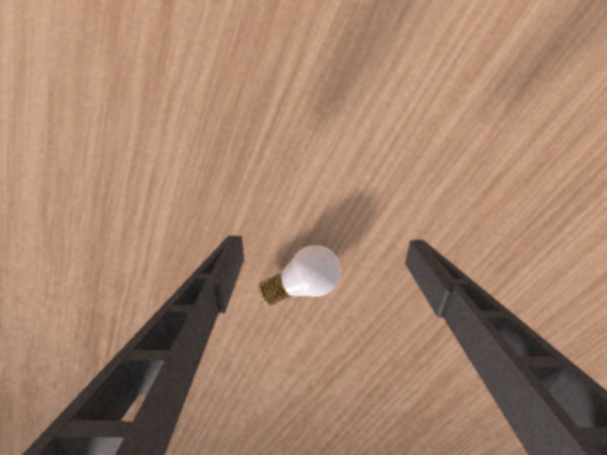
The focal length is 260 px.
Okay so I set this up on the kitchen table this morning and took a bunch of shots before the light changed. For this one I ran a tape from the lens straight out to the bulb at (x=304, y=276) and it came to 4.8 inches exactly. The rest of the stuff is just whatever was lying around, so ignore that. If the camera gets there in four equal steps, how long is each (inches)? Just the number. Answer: 1.2
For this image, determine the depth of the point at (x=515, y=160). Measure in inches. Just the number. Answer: 5
